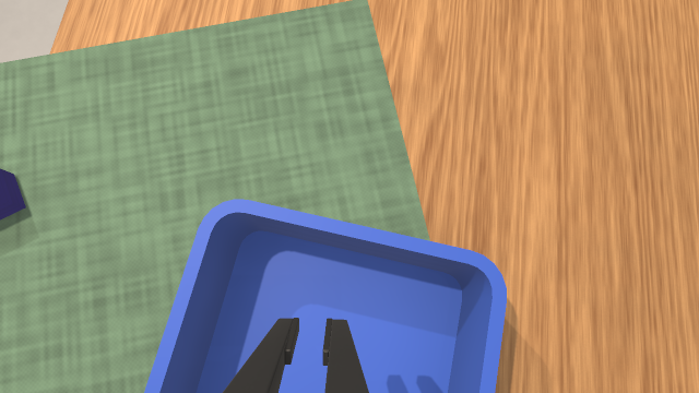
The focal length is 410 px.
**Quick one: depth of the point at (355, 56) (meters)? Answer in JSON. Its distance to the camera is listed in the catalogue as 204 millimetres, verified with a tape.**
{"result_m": 0.204}

